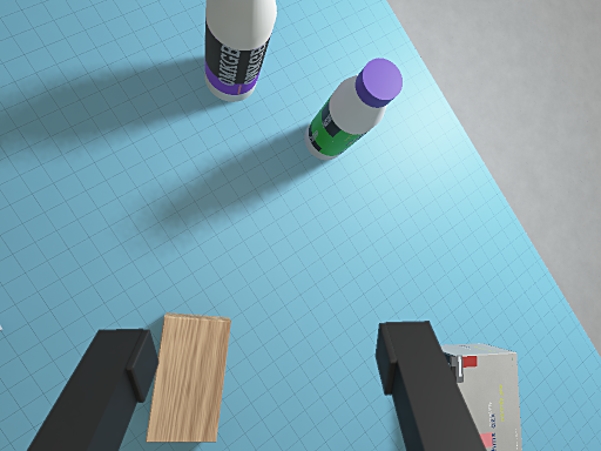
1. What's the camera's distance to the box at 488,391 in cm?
34.4 cm
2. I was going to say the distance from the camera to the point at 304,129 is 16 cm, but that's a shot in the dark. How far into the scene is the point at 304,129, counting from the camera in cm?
37.7 cm
